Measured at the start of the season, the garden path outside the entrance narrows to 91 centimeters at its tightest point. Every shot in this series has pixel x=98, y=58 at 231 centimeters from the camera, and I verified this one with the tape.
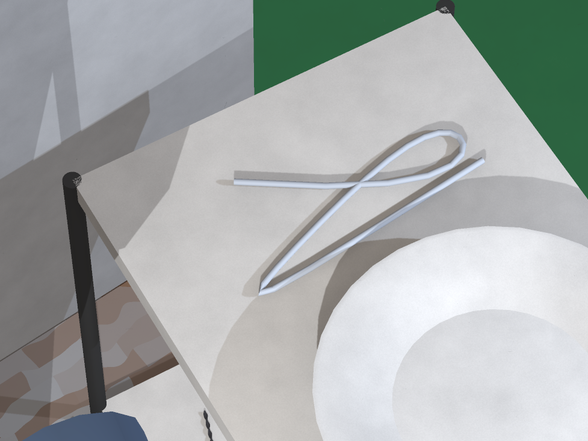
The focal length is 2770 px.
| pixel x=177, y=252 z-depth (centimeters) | 169 |
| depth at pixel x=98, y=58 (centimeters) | 231 |
